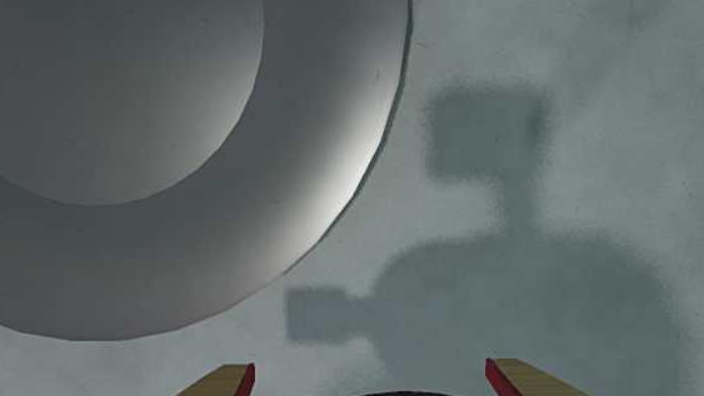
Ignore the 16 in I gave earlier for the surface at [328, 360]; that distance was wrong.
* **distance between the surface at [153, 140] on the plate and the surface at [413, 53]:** 4.4 in
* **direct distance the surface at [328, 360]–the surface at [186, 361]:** 2.5 in
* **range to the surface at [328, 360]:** 7.5 in
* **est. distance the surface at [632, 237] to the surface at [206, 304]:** 6.7 in
